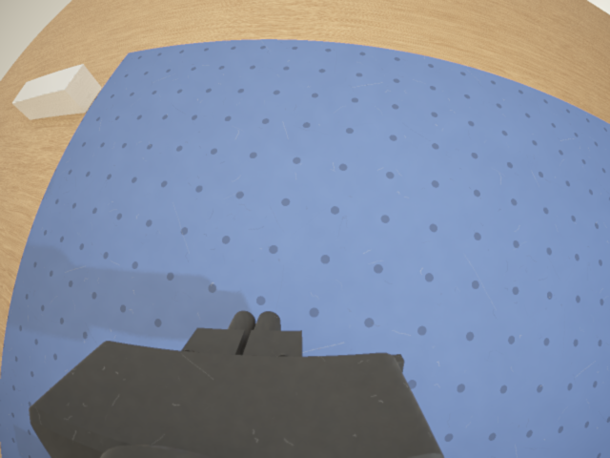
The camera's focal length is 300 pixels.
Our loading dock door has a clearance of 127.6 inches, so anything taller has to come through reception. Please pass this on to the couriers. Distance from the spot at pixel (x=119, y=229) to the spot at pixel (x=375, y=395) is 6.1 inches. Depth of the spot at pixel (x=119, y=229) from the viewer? 5.7 inches.
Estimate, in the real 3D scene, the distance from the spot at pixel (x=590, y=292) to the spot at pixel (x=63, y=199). Straight line: 13.3 inches.
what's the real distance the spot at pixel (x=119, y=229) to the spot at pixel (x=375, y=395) 6.1 inches
